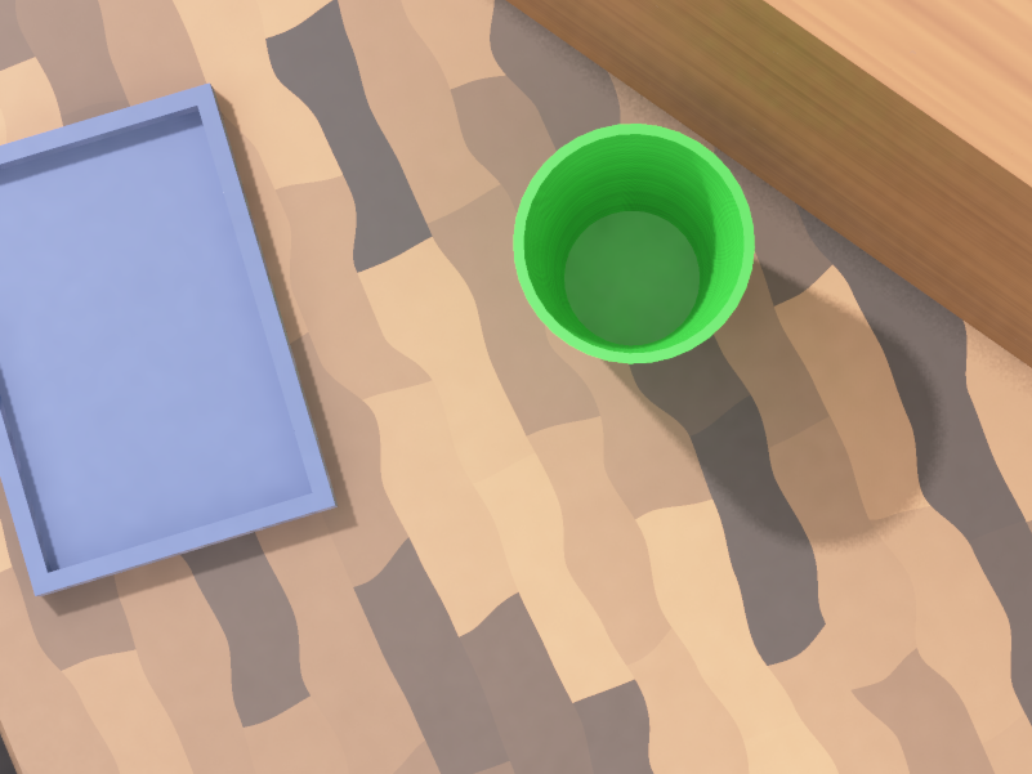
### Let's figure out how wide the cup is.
6.9 centimeters

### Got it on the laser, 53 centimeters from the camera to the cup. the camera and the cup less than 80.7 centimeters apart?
yes

